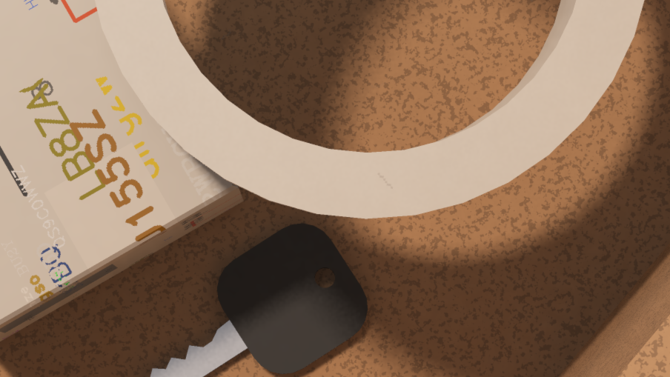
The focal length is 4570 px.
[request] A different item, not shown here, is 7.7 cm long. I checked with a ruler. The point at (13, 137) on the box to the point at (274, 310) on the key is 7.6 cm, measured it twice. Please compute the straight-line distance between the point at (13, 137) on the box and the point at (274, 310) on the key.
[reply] 7.6 cm
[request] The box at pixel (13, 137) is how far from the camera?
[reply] 85.1 cm
